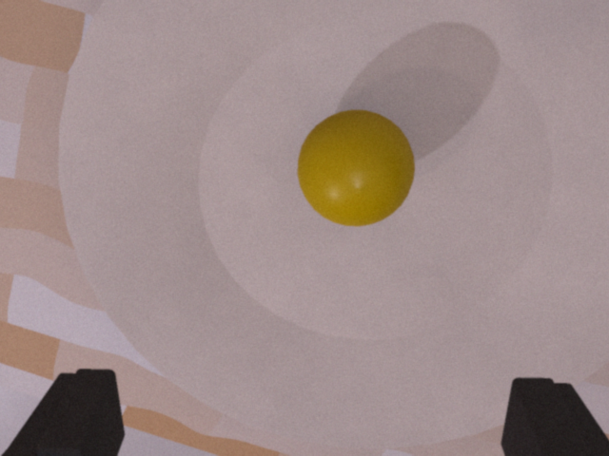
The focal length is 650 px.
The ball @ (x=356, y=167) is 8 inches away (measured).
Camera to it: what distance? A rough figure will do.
From what you told me, 8 inches.
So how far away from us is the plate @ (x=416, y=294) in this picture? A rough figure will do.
That's 10 inches.
